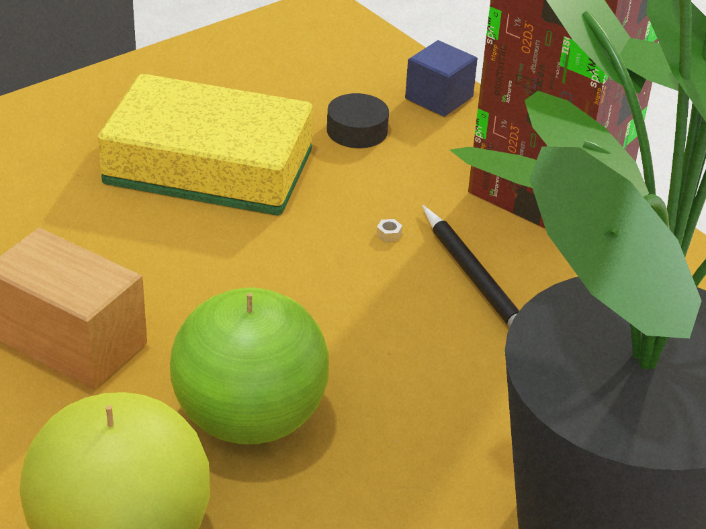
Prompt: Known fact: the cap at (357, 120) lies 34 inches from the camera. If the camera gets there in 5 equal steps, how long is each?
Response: 6.8 inches

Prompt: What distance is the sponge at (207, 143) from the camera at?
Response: 31.7 inches

